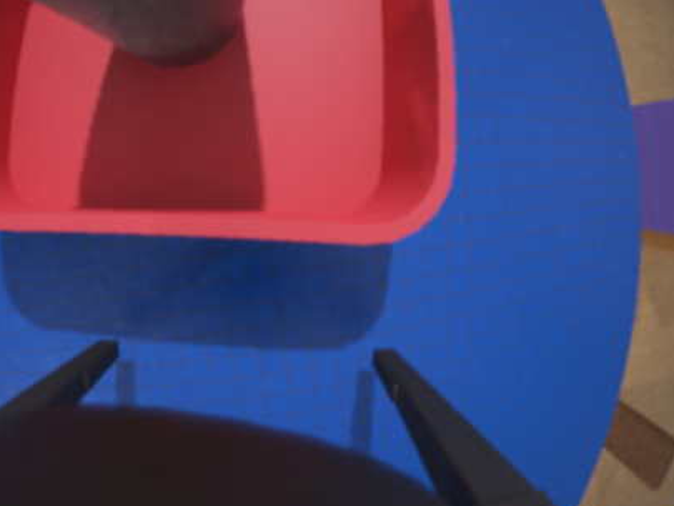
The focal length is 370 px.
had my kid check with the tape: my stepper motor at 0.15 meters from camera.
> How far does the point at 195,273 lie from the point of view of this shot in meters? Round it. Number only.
0.14
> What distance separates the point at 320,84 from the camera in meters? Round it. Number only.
0.13
